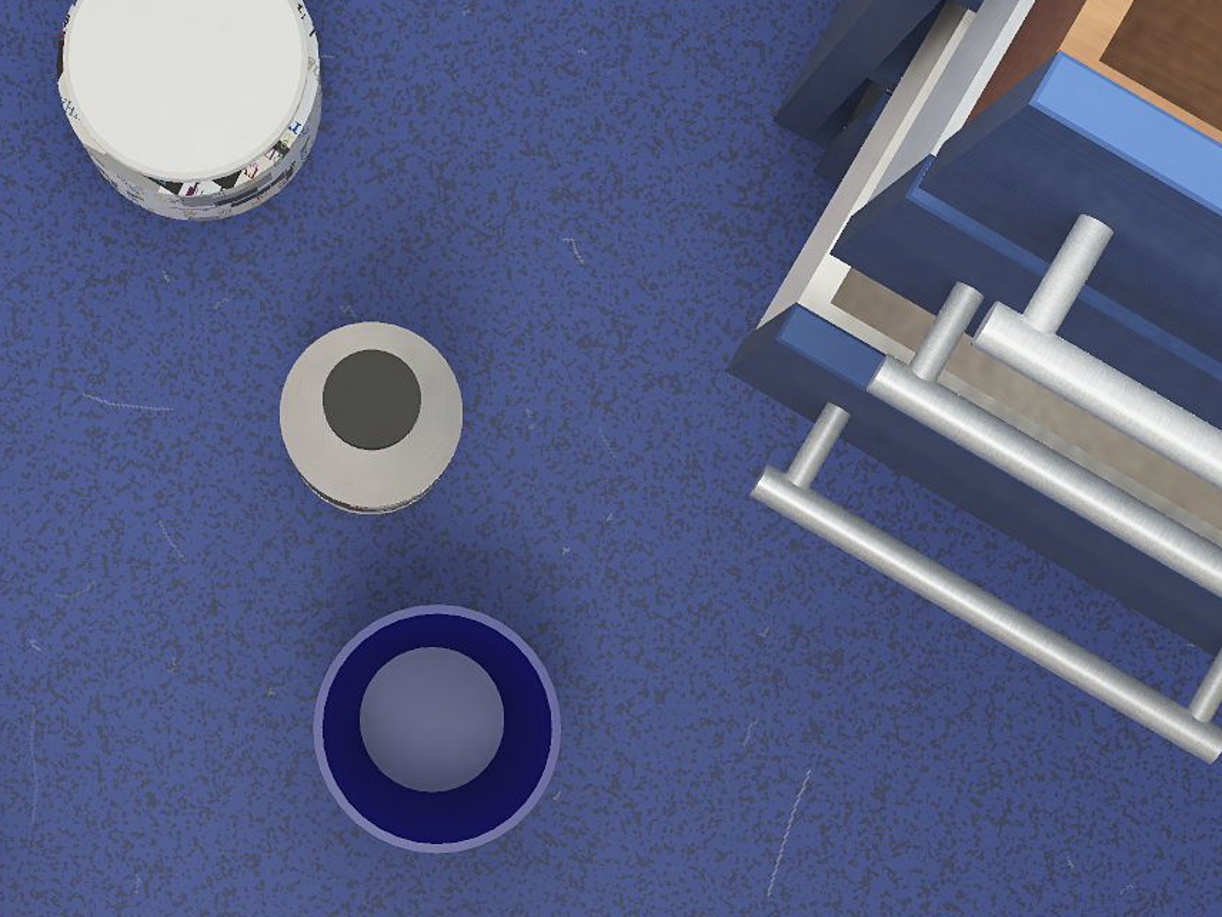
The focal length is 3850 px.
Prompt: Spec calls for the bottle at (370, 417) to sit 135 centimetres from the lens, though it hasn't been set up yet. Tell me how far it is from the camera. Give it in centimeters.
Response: 116

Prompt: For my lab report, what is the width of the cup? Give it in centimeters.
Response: 8

